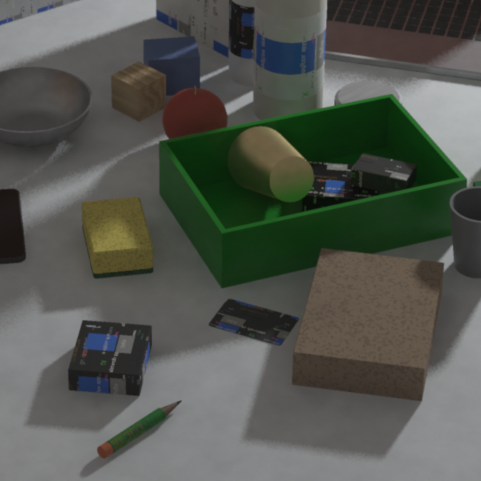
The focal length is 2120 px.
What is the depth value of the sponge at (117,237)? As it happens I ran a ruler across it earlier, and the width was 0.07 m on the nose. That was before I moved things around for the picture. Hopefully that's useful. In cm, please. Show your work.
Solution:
Physical span = 7.0 cm (given)
Edge pixels: (85, 240), (149, 234)
Span in the image = sqrt((149 - 85)^2 + (240 - 234)^2) = 64 px
Depth = focal length * physical span / span in the image = 2120 * 7.0 / 64 = 231.9 cm
